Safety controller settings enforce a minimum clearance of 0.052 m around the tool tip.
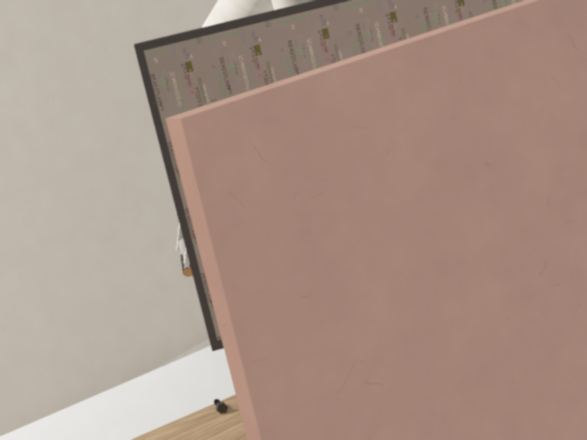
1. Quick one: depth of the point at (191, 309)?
I'd estimate 4.73 m.
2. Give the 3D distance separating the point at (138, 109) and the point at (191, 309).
Approximately 0.67 m.
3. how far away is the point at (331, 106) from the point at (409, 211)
About 0.103 m.
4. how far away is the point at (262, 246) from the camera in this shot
The point at (262, 246) sits about 0.996 m away.
